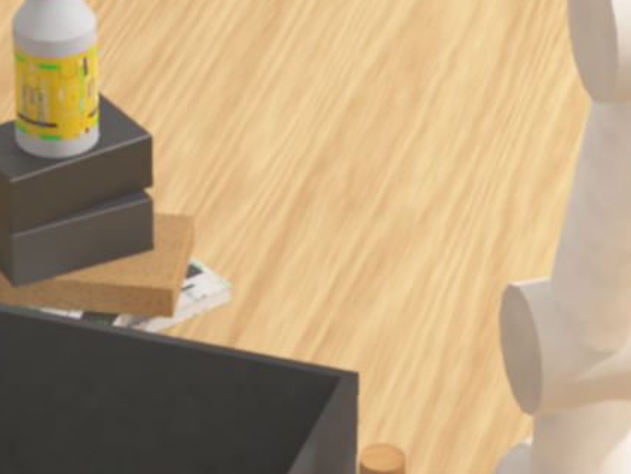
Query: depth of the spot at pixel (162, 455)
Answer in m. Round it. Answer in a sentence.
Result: I'd say 2.4 m.
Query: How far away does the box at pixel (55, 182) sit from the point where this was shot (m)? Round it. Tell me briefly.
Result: Somewhere near 2.7 m.
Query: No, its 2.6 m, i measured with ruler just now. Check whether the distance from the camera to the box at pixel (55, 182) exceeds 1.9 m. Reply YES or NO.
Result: YES
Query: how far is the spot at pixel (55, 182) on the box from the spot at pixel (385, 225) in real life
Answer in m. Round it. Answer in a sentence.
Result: It comes to 0.3 m.
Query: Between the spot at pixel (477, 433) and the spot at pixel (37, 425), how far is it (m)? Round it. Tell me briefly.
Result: 0.4 m
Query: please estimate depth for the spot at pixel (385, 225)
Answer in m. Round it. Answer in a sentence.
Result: The camera is 2.8 m from the spot at pixel (385, 225).
